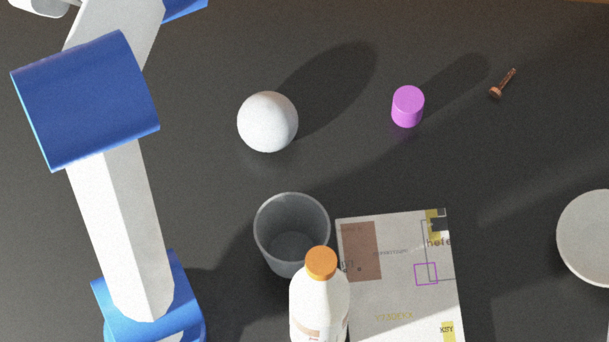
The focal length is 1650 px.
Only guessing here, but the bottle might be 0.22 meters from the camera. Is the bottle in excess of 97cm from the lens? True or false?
true
